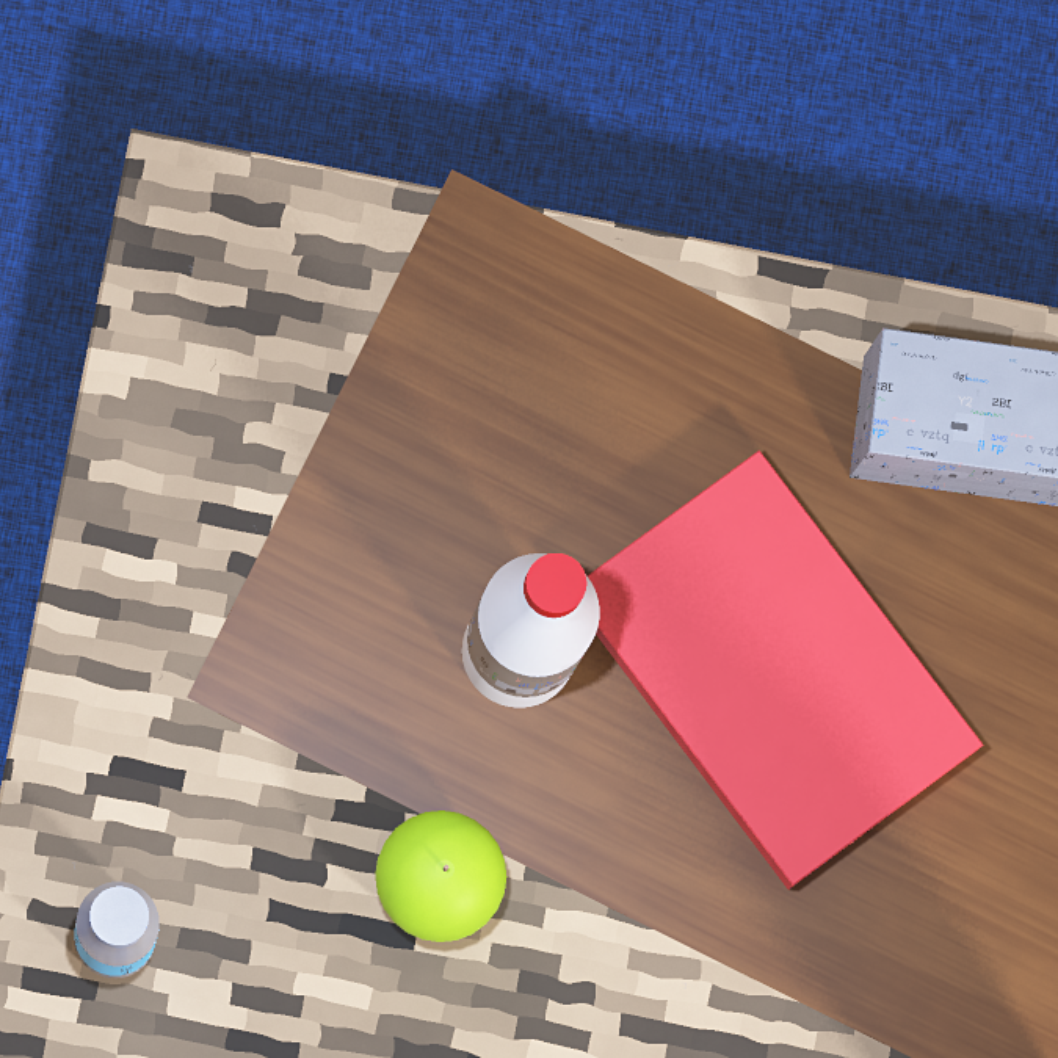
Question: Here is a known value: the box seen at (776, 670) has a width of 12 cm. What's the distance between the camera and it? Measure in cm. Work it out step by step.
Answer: Actual size = 12.0 cm (as stated)
Opposite edges: (678, 741), (869, 597)
Apparent size = √((869 − 678)² + (741 − 597)²) = 239 px
Focal length ≈ 6850 px
Depth = focal length × actual size / apparent size = 6850 × 12.0 / 239 = 343.9 cm
